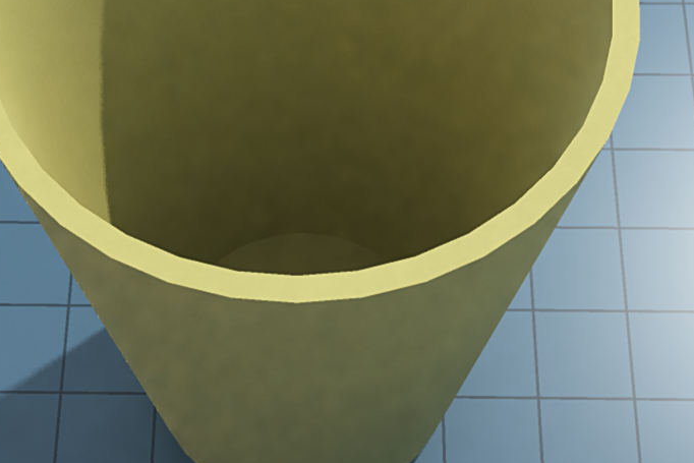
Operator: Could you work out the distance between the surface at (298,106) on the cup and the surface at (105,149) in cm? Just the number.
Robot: 3.9
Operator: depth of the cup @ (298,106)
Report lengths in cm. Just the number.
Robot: 24.5
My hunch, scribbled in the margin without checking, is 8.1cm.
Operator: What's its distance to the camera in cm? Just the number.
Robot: 24.5
